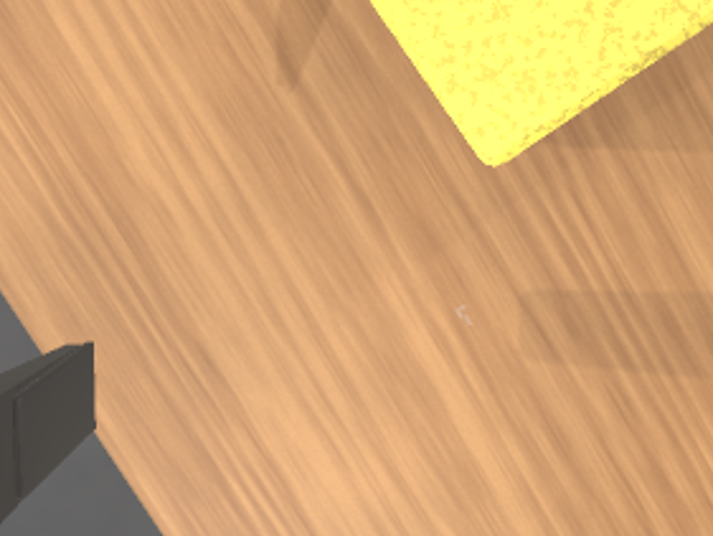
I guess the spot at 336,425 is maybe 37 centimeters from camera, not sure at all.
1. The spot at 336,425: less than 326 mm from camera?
yes
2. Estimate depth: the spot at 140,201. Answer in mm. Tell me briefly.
About 190 mm.
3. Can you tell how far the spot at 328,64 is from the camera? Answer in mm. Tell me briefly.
It's about 176 mm away.
